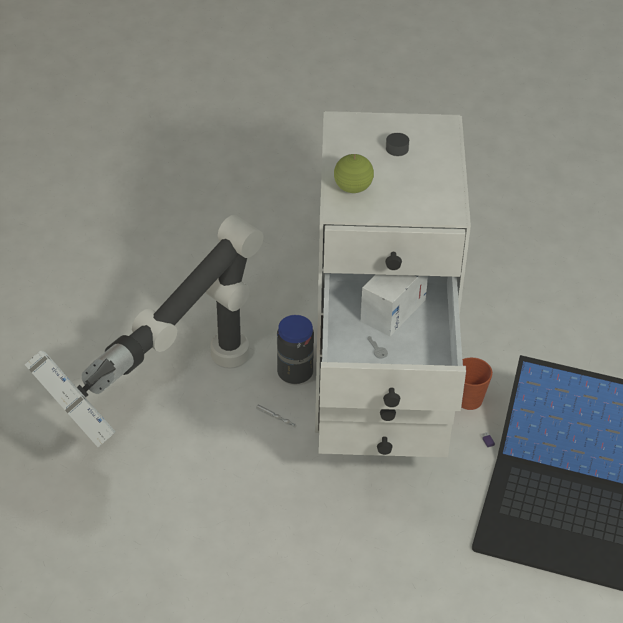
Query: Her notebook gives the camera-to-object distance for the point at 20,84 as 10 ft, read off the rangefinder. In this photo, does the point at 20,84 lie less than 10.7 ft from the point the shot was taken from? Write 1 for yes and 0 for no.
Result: 1
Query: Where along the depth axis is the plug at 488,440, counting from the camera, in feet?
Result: Along the camera's viewing axis, the plug at 488,440 is 7.7 ft out.
